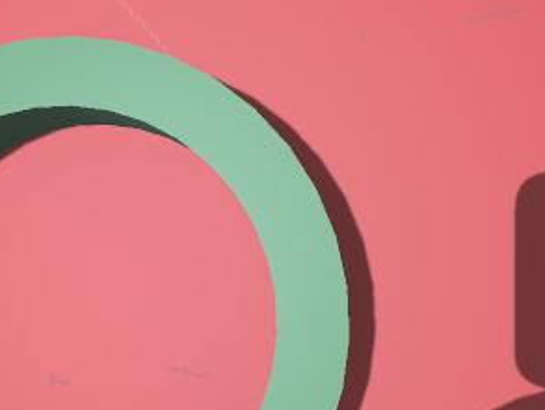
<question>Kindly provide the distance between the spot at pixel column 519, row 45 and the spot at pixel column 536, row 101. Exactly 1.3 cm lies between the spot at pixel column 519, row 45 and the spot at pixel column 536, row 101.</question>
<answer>It comes to 1.3 cm.</answer>
